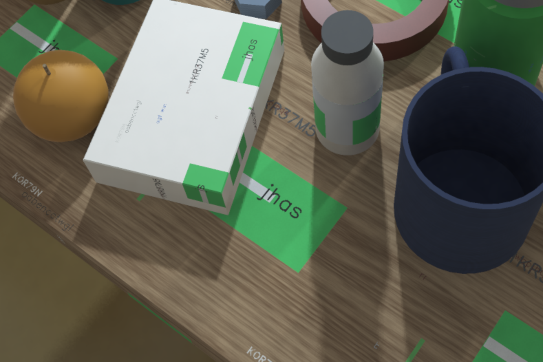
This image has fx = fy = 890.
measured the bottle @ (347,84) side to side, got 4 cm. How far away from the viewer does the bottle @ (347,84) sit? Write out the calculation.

Physical span: about 4.0 cm (your figure)
Edges: (312, 82), (382, 82)
Apparent span = 382 - 312 = 70 px
Distance = focal length * physical span / apparent span = 890 * 4.0 / 70 = 50.9 cm
